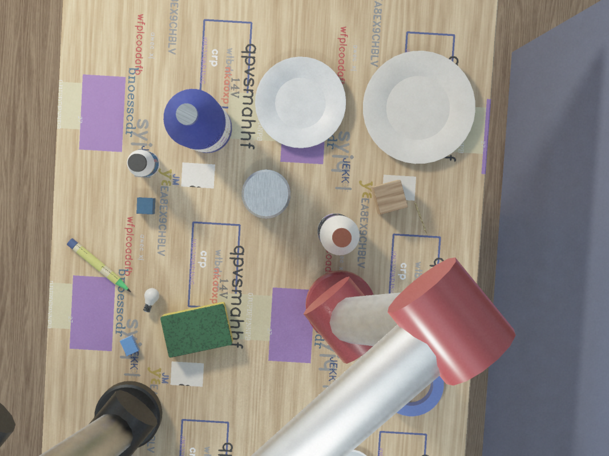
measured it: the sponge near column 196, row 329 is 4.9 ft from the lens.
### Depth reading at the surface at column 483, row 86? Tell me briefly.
The depth is 5 ft.

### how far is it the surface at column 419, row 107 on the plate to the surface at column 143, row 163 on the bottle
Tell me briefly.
It comes to 1.6 ft.

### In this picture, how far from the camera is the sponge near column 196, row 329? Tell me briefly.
Depth: 4.9 ft.

